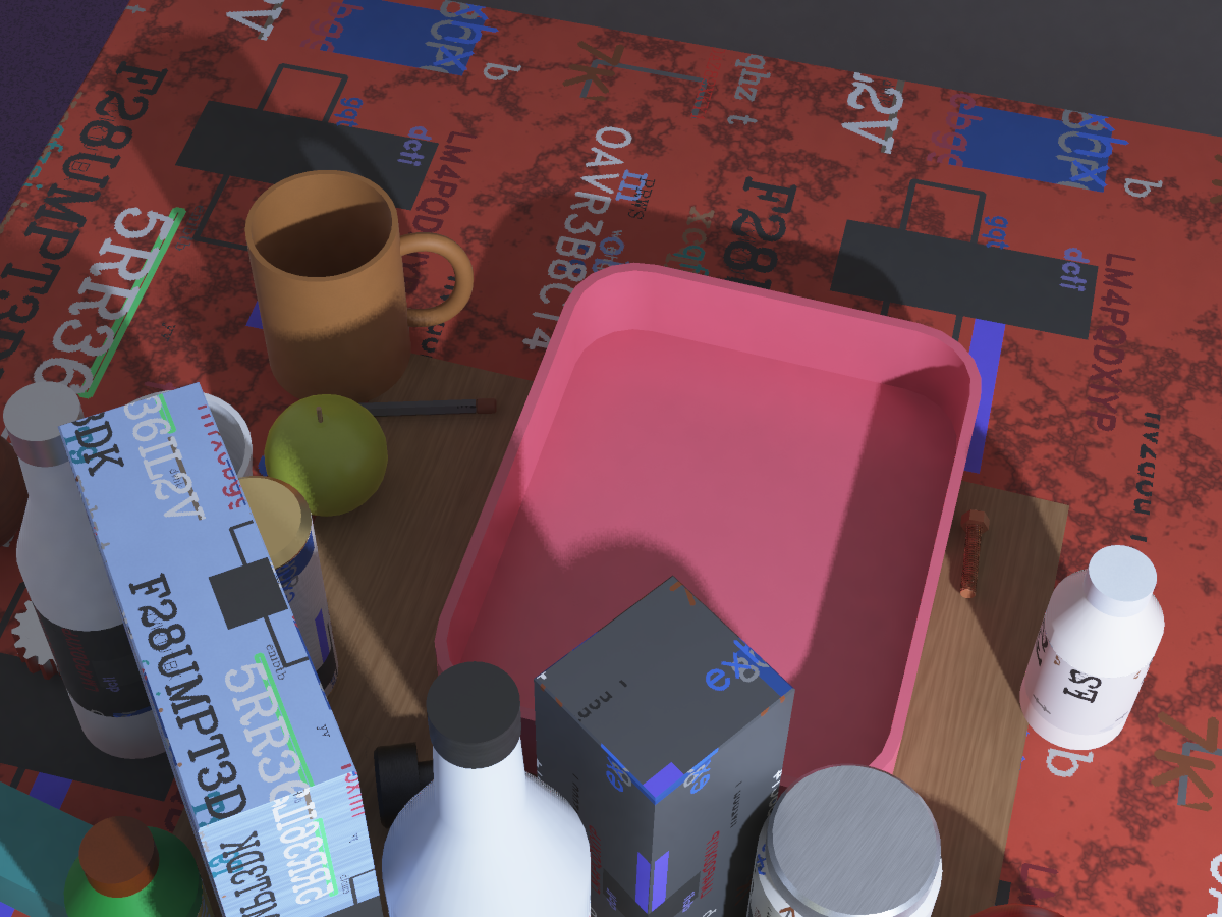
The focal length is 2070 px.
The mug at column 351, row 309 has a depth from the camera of 1.05 meters.
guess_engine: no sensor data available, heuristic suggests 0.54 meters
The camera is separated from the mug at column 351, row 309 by 1.05 meters.
